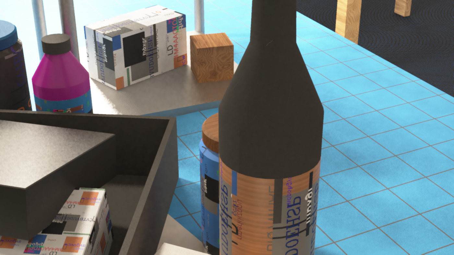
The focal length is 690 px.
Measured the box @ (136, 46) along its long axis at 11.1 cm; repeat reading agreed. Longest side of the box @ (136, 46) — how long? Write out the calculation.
True size = 11.1 cm (from the question)
So the length is 11.1 cm.
